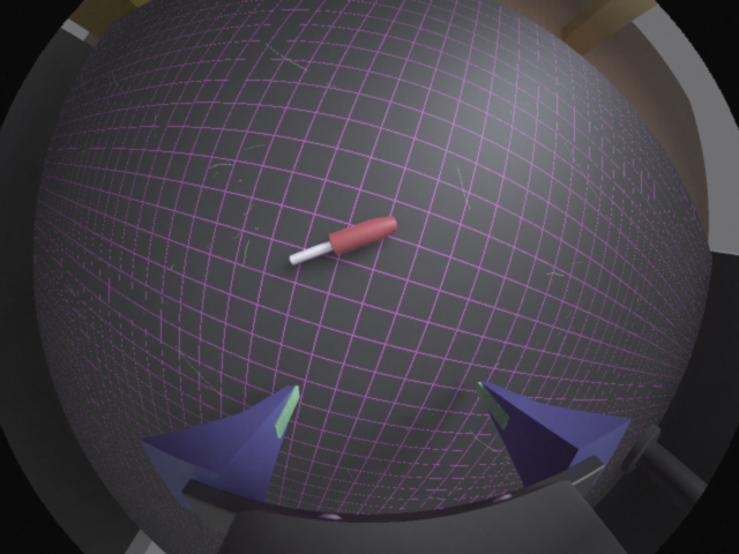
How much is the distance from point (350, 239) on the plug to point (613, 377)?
About 22.4 cm.
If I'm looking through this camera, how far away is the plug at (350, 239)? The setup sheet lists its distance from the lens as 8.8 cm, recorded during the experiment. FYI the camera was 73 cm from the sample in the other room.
8.8 cm.
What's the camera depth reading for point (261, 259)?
About 9.7 cm.
